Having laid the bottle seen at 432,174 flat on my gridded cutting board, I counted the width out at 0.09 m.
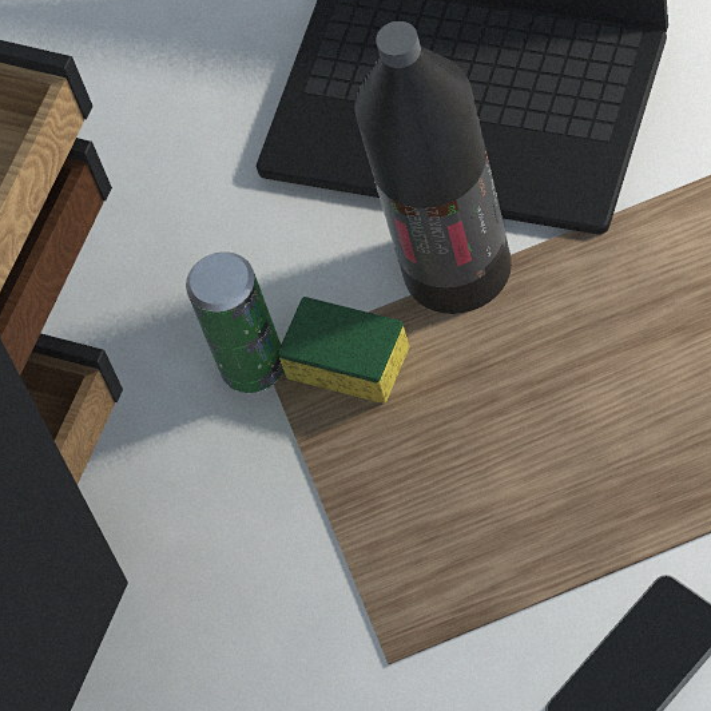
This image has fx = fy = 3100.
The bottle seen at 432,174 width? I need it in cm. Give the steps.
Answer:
True size ≈ 9.0 cm, as given
There's nothing to calculate: the width is 9.0 cm.
